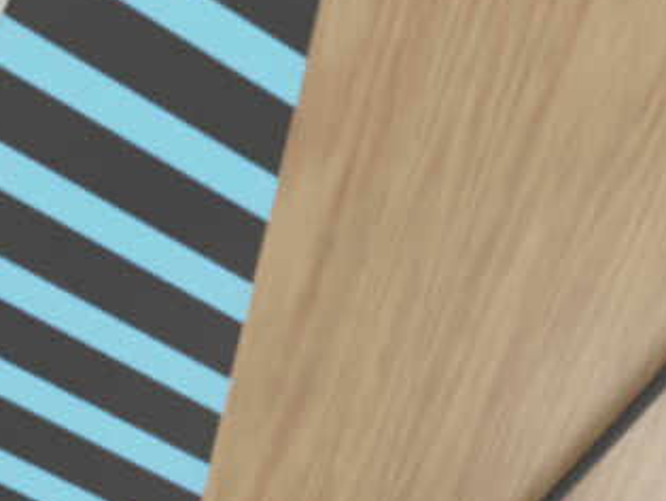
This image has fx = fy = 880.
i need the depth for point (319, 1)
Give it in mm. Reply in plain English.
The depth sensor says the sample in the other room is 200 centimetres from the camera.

It's roughly 233mm from the lens.

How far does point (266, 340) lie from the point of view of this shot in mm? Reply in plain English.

Its depth is about 275mm.

